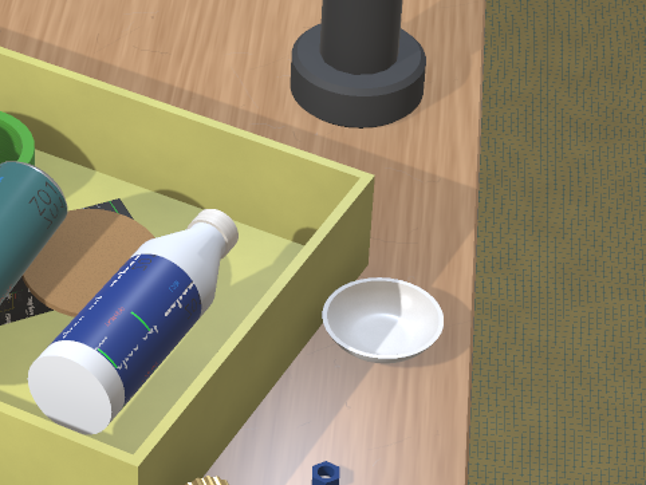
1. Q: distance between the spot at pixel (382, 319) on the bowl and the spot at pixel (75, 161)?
0.26 metres
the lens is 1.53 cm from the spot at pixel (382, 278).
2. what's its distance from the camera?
I think there's been a mix-up: it looks like 1.53 metres, not 1.53 cm.
